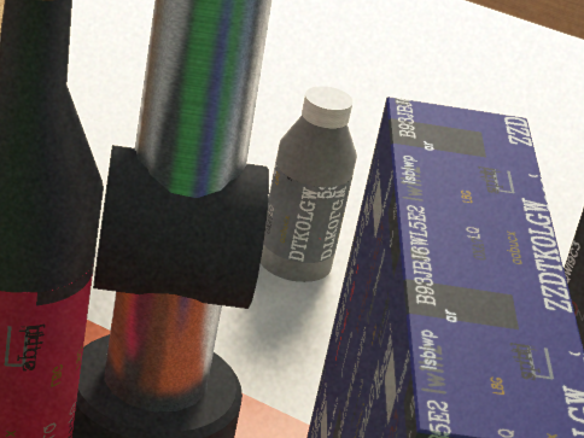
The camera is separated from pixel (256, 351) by 97.2 cm.
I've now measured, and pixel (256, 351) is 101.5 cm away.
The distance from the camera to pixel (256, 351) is 101.5 cm.
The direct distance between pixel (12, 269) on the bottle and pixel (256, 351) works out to 29.3 cm.
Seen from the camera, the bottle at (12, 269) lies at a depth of 74.9 cm.
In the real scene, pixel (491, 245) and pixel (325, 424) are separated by 15.4 cm, point to point.
